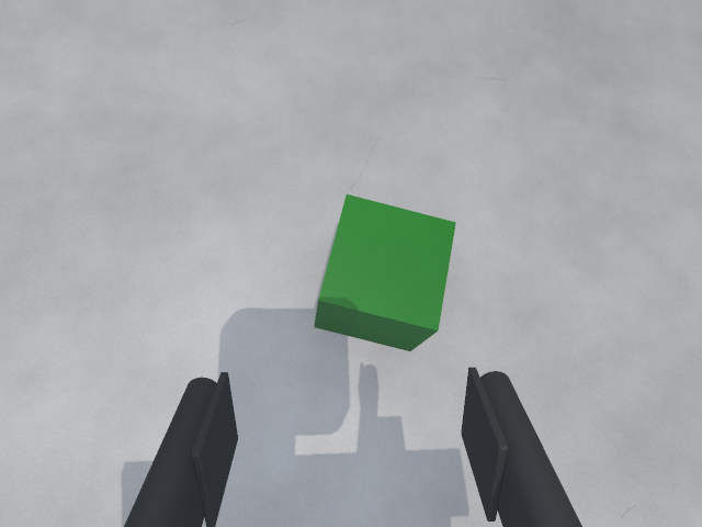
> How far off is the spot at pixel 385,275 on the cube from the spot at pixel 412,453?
73 millimetres.
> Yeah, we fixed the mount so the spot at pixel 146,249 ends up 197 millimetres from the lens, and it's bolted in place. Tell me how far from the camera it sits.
197 millimetres.
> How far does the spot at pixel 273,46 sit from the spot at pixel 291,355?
158 millimetres.
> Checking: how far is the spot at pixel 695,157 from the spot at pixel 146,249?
275 millimetres.
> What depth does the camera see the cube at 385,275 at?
161 millimetres.
